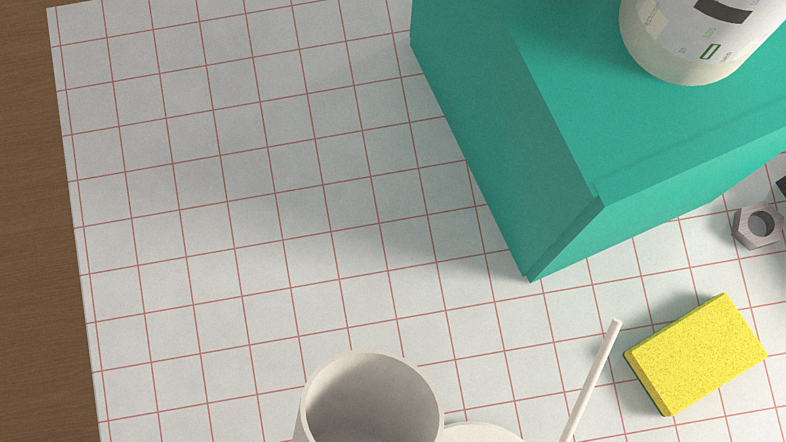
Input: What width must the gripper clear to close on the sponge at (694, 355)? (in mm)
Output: 68
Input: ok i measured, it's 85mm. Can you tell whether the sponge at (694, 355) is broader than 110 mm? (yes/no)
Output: No.
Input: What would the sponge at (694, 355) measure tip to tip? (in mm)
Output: 135
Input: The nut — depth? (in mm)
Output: 1184
